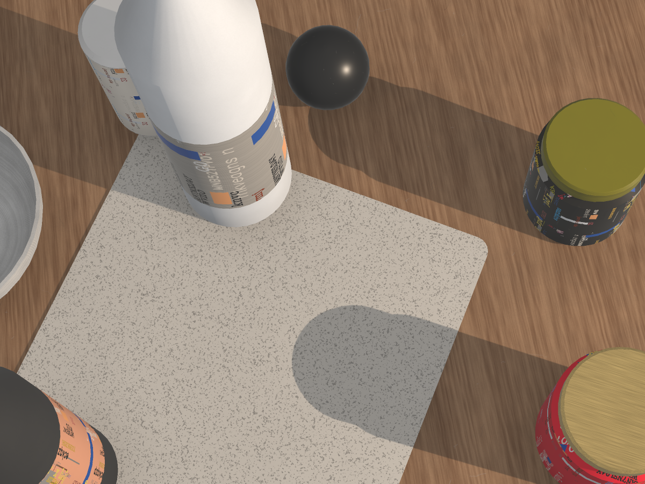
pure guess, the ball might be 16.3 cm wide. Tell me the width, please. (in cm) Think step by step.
Distance ≈ 85.7 cm
Edges: (286, 67), (368, 67)
Size in the image = 368 − 286 = 82 px
Focal length ≈ 1100 px
Physical size = distance × size in the image ÷ focal length = 85.7 × 82 ÷ 1100 = 6.4 cm
